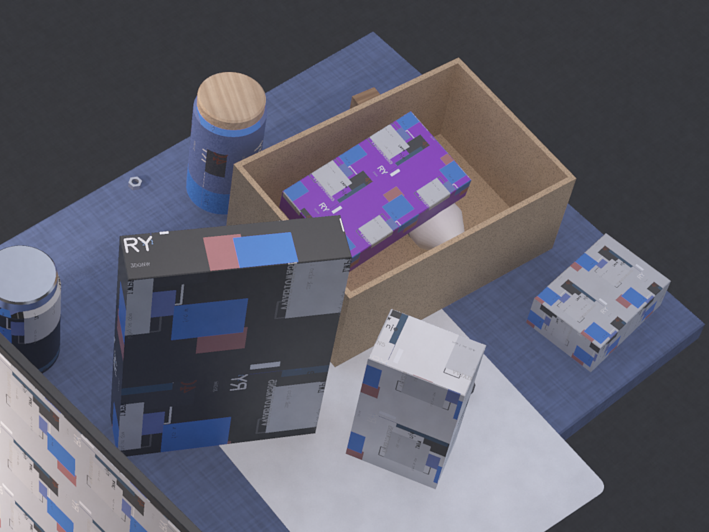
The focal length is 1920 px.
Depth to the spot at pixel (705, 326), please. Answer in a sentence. It's roughly 9.4ft from the lens.
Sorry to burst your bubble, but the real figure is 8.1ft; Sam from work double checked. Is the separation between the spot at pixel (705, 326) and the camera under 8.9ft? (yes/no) Yes.
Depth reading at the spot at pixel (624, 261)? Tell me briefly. Depth: 5.8ft.
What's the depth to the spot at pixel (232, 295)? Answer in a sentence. That's 4.8ft.
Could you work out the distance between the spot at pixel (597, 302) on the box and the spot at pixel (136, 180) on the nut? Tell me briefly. Straight line: 1.5ft.
